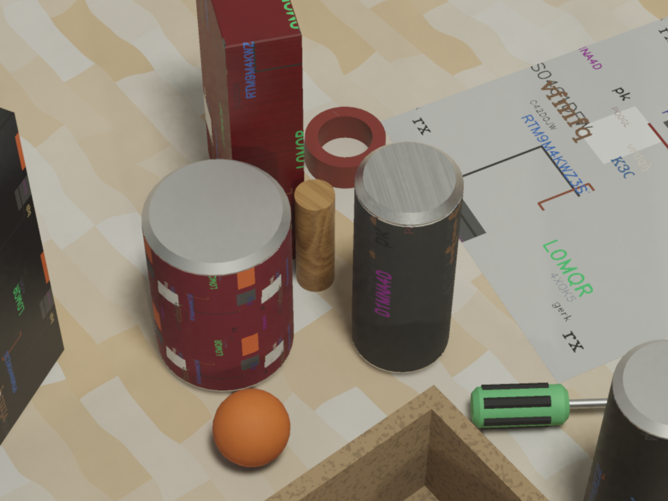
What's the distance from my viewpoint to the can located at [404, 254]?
around 83 centimetres

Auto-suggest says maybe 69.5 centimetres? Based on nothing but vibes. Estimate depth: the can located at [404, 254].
around 83 centimetres

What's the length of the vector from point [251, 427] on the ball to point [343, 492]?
around 6.7 centimetres

